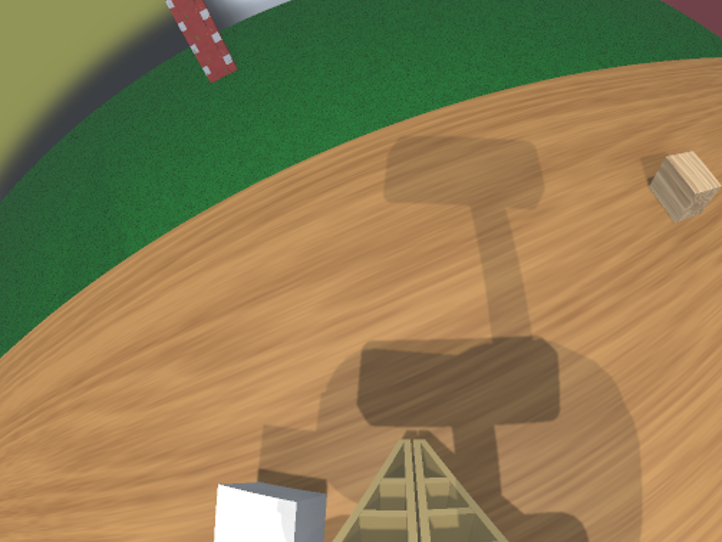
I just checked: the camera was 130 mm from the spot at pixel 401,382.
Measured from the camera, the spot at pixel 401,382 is 130 mm away.
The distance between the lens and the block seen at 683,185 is 118 mm.
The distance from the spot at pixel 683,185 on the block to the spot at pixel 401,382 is 162 mm.
